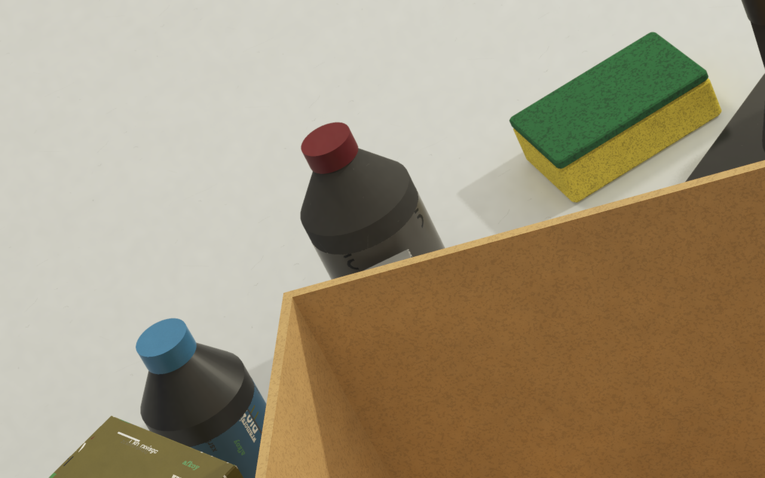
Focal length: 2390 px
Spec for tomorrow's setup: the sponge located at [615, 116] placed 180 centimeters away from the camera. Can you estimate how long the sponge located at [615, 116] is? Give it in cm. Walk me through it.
Depth ≈ 147.7 cm
Opposite edges: (534, 165), (698, 65)
Size in the image = √((698 - 534)² + (165 - 65)²) = 192 px
True size = depth × size in the image / focal length = 147.7 × 192 / 2390 = 11.9 cm
